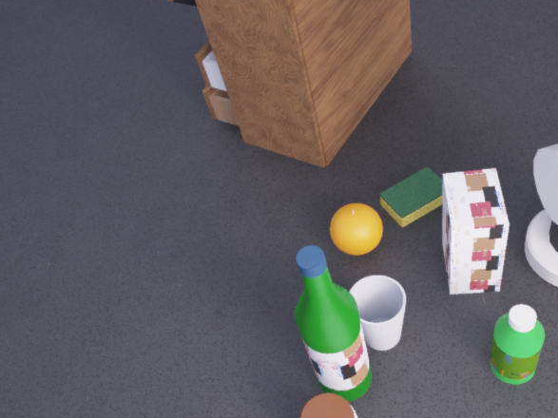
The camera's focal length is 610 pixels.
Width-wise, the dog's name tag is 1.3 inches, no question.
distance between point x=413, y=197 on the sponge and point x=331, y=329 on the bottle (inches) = 15.1
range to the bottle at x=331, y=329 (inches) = 27.2
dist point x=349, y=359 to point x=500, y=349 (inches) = 7.5
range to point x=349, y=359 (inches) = 29.4
